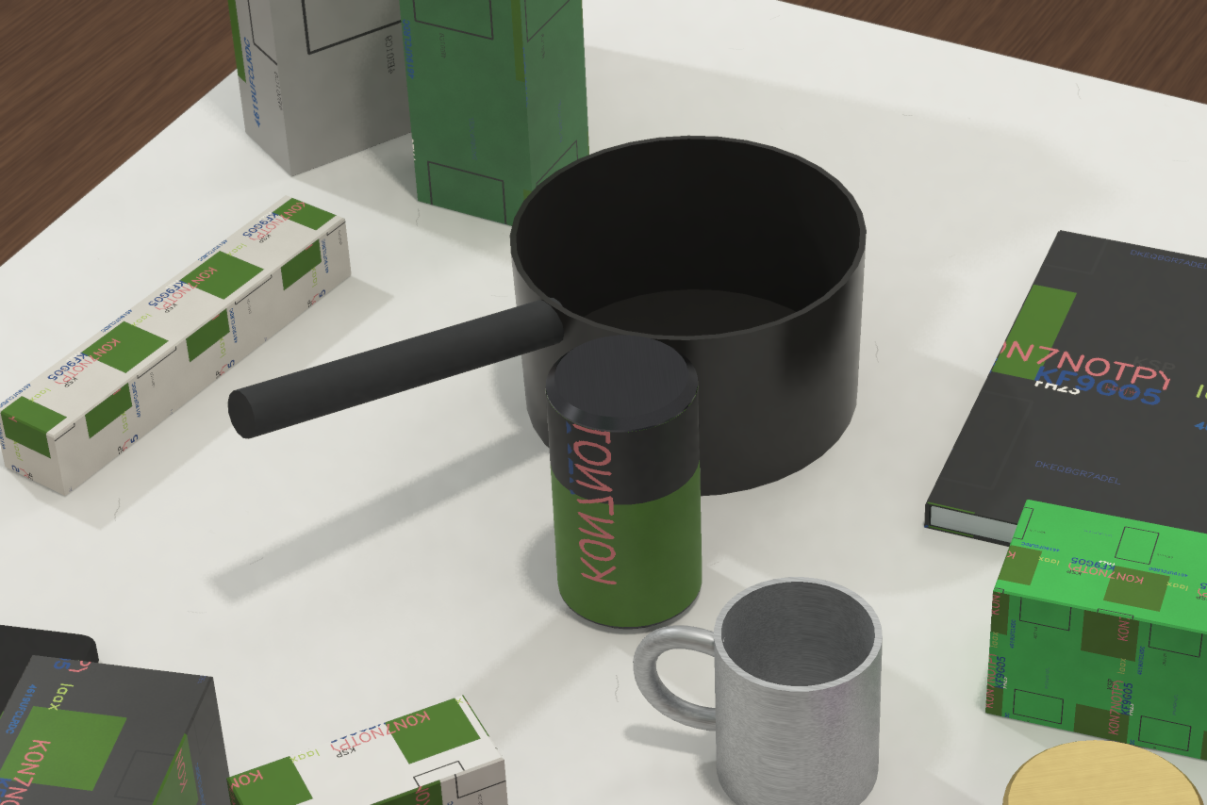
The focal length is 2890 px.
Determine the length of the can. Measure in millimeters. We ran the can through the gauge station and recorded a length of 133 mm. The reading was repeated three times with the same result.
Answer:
133 mm
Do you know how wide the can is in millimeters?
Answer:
65 mm
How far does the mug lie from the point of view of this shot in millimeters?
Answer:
1171 mm
